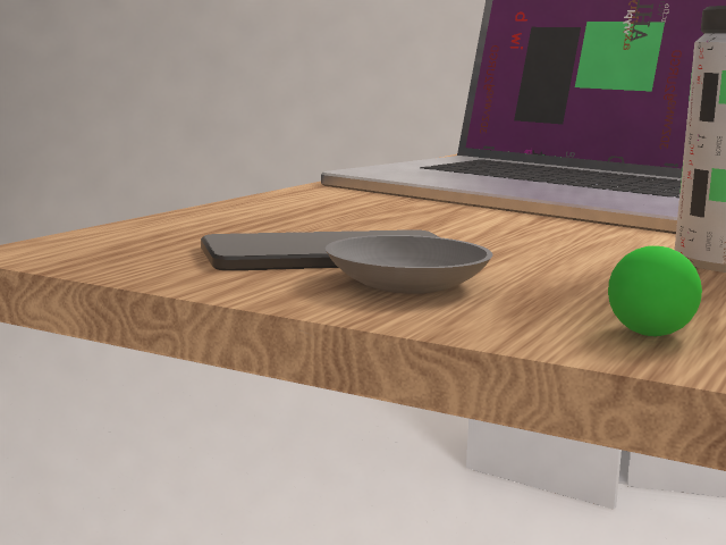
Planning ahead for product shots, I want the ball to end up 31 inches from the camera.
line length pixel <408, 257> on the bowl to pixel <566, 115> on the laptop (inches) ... 20
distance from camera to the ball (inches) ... 17
